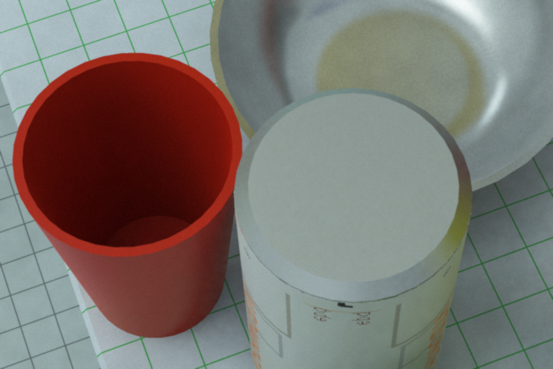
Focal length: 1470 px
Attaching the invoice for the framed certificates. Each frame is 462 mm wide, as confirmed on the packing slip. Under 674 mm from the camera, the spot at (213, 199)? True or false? True
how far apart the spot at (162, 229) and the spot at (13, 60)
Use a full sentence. The straight-line distance between the spot at (162, 229) and the spot at (13, 60) is 96 mm.
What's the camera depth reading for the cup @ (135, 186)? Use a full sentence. The z-distance from the camera to the cup @ (135, 186) is 513 mm.
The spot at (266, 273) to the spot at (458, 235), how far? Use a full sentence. A straight line from the spot at (266, 273) to the spot at (458, 235) would be 53 mm long.
